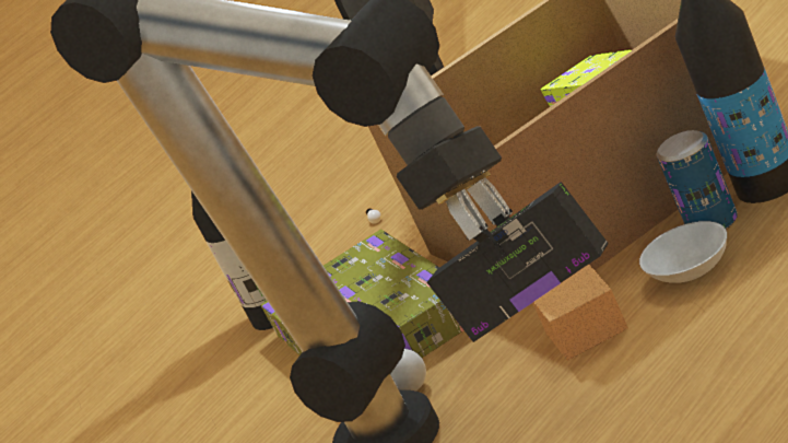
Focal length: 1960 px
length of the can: 12 cm
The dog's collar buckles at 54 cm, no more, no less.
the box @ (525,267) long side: 18 cm
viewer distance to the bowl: 243 cm
